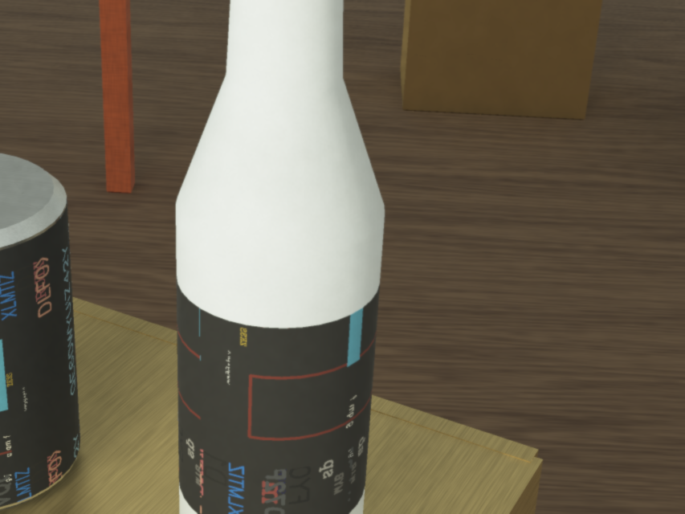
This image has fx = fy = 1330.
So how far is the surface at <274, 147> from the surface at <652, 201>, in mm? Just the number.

2415

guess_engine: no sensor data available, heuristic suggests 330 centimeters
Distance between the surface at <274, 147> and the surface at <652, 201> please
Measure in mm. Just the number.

2415

